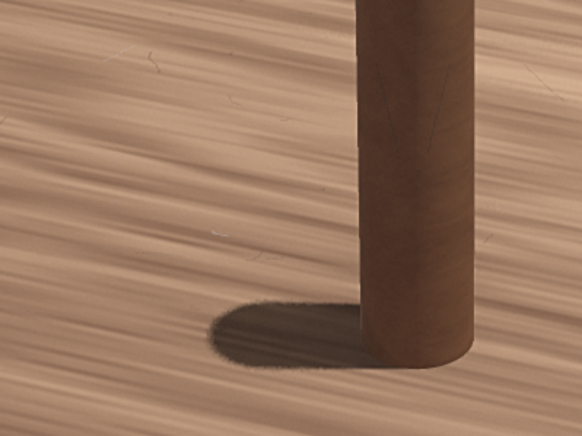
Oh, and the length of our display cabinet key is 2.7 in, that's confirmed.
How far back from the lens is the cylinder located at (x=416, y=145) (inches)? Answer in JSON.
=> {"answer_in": 25.8}
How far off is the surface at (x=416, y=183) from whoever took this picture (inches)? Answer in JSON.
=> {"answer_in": 25.9}
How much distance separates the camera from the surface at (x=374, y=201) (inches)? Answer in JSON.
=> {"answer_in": 26.1}
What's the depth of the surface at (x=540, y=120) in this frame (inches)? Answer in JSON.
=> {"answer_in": 29.3}
